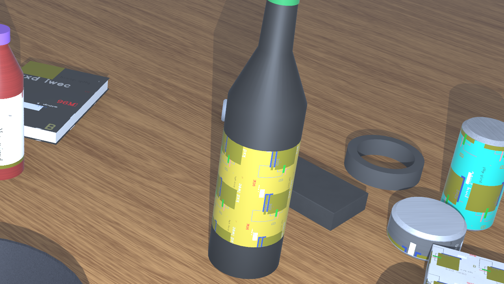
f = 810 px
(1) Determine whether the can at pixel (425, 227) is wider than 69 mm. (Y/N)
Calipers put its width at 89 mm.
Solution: Y.
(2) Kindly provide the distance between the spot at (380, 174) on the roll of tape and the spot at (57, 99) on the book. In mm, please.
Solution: About 465 mm.
